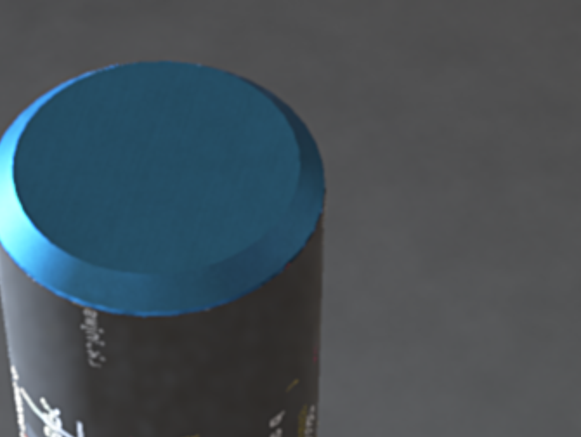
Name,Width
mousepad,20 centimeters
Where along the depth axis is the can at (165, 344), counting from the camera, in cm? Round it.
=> about 33 centimeters
